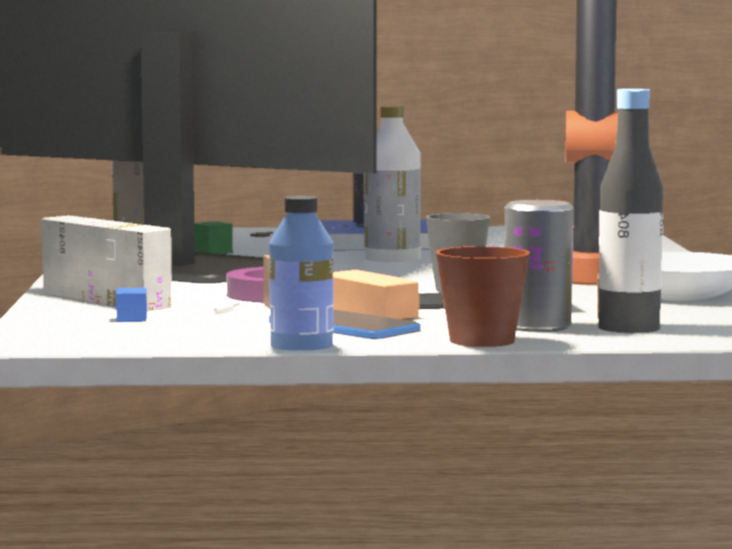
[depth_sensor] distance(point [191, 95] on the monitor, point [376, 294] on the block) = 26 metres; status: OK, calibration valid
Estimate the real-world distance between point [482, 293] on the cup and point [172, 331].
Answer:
~0.3 metres.
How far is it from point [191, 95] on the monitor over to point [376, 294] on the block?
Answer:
26 metres can't be right. It looks like about 0.4 metres.
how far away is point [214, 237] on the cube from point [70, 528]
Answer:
~1.9 metres.
